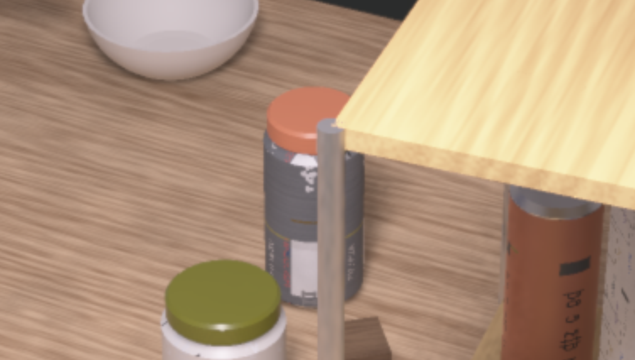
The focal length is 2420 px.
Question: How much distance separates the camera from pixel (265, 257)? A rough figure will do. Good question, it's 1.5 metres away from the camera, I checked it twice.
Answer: 1.5 metres

